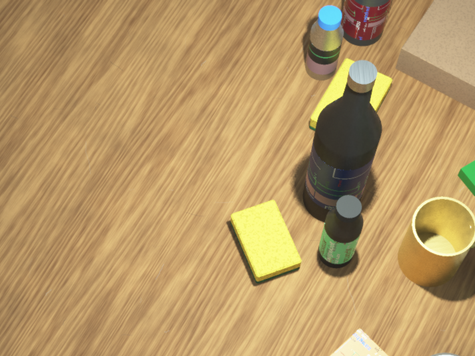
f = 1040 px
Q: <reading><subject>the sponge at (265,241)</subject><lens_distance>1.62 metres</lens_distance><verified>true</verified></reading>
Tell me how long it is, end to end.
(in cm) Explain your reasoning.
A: Distance from the camera = 162.0 cm (as stated)
Edge pixels: (251, 207), (280, 275)
Size in pixels = √((280 − 251)² + (275 − 207)²) = 74 px
Actual size = distance from the camera × size in pixels ÷ focal length = 162.0 × 74 ÷ 1040 = 11.5 cm
